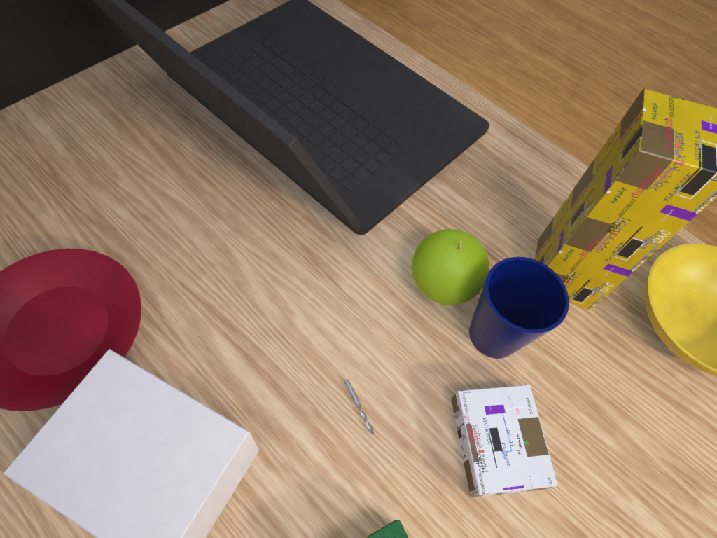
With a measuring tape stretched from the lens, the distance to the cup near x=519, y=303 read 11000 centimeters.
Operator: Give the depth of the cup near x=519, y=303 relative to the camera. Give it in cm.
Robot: I think there's been a mix-up: it looks like 48.5 centimeters, not 11000 centimeters.
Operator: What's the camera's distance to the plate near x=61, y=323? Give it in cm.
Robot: 47.3 centimeters.
